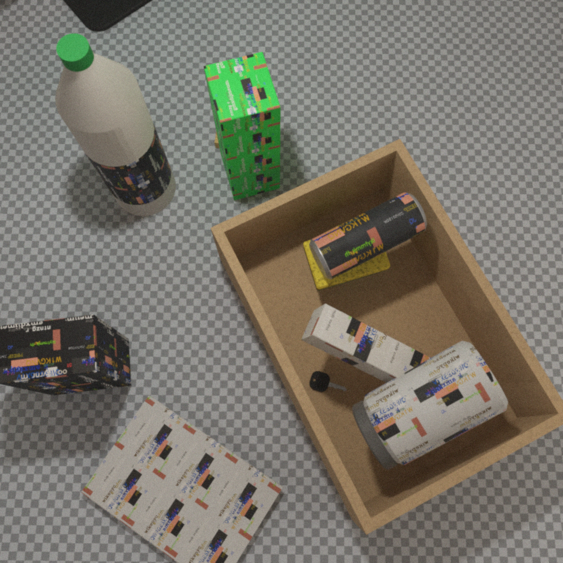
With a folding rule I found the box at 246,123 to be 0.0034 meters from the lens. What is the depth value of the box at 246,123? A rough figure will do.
Roughly 0.66 meters. The 0.0034 meters figure must have the wrong number or unit.
